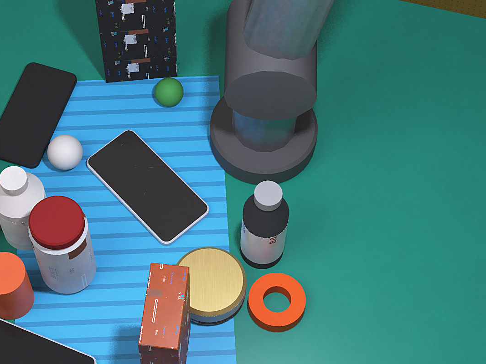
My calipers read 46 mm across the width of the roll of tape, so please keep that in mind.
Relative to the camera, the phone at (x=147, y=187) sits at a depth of 975 mm.
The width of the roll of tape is 46 mm.
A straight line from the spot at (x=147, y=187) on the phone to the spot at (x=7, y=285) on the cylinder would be 162 mm long.
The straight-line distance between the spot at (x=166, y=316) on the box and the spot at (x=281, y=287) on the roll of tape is 164 mm.
